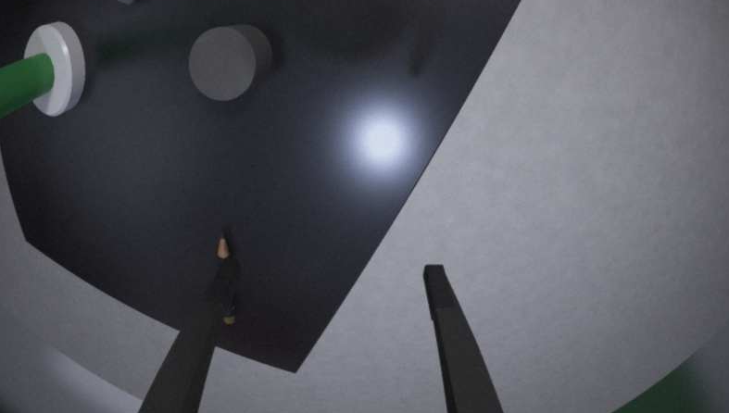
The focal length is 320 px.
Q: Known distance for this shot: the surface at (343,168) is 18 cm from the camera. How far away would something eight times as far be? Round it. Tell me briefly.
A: It works out to 144 cm.
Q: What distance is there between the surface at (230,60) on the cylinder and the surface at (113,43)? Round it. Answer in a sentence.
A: A string stretched from the surface at (230,60) on the cylinder to the surface at (113,43) would measure 10 cm.
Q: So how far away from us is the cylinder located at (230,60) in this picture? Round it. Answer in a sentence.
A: Measured from the camera, the cylinder located at (230,60) is 12 cm away.
